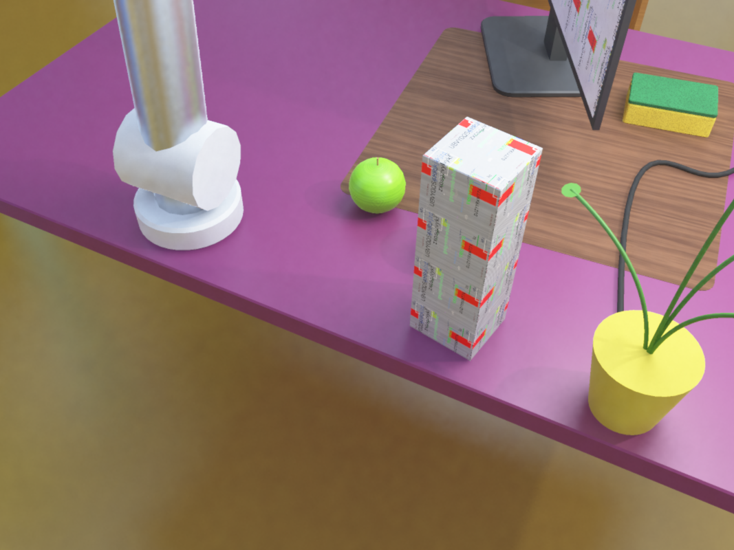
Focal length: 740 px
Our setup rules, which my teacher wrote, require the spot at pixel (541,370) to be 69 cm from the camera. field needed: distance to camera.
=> 74.8 cm.
